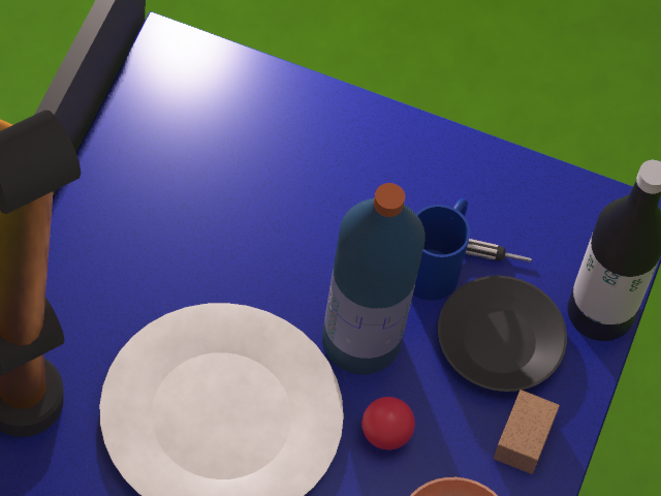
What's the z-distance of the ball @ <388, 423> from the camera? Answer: roughly 8.2 ft
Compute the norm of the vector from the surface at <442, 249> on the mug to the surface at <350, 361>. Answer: roughly 0.6 ft
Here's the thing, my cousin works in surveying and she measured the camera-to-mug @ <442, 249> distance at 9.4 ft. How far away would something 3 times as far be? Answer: 28.2 ft
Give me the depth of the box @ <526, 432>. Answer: roughly 8.9 ft
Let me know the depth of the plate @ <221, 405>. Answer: roughly 9 ft
